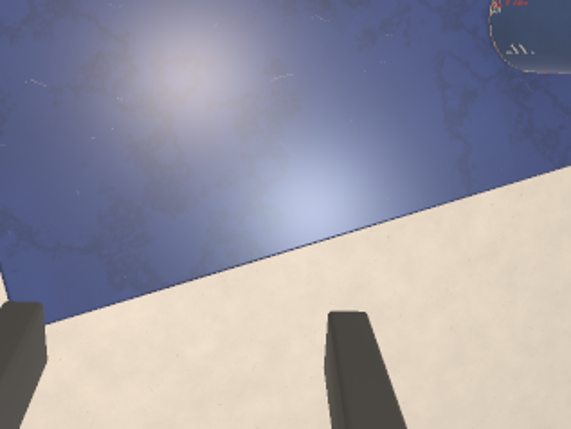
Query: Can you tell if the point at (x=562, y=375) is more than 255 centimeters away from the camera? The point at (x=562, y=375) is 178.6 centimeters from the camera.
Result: No
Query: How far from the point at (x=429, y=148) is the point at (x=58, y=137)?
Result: 25 centimeters
